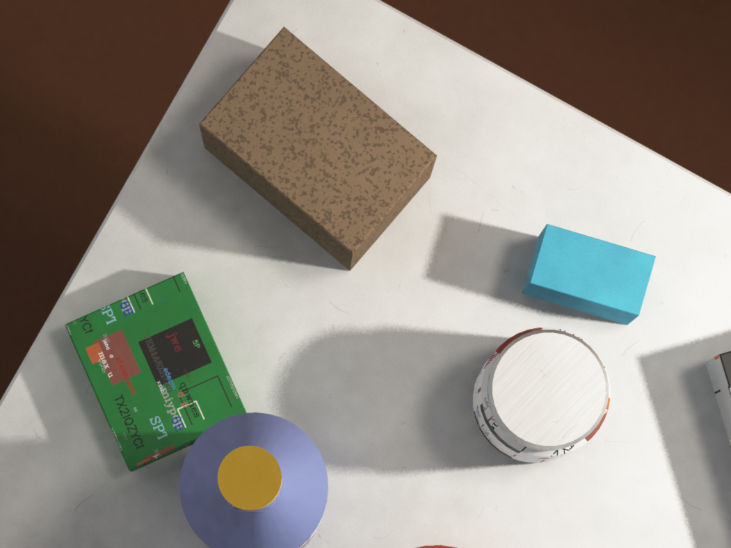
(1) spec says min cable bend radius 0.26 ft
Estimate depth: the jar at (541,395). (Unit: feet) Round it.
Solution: It's about 5 ft away.
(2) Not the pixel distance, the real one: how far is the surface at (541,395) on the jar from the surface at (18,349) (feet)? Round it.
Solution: They're about 3 ft apart.
